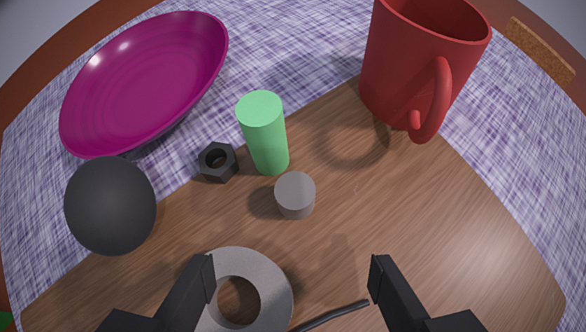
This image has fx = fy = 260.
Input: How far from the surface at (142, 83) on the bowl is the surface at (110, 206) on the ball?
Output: 16.9 centimetres
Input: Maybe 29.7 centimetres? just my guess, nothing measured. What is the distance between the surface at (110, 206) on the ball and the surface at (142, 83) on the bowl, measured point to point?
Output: 16.9 centimetres
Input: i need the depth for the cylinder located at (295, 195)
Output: 15.1 centimetres
